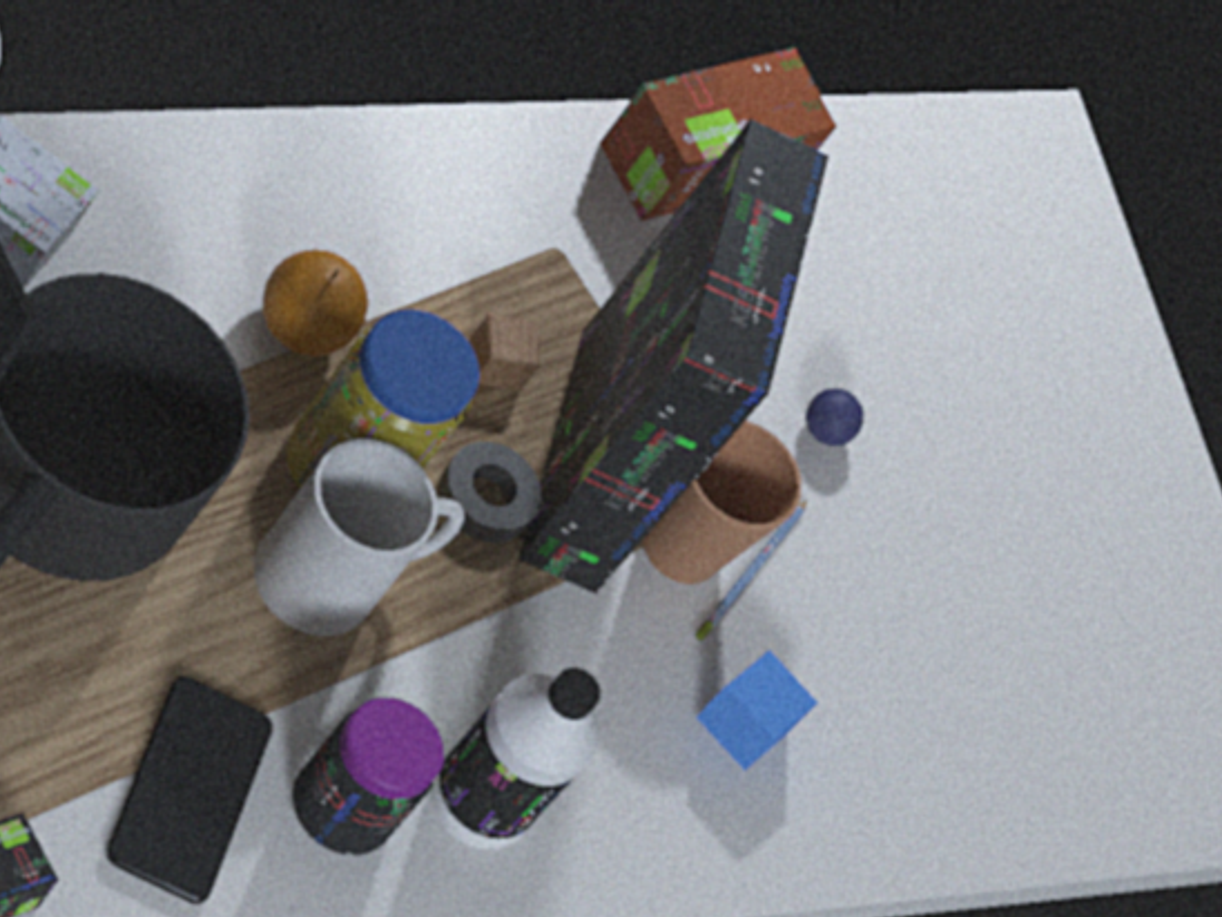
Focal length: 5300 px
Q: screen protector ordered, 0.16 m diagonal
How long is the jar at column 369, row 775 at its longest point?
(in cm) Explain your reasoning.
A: Depth ≈ 324.3 cm
Edges: (316, 839), (421, 711)
Apparent size = √((421 - 316)² + (839 - 711)²) = 166 px
Actual size = depth · apparent size / focal length = 324.3 · 166 / 5300 = 10.2 cm
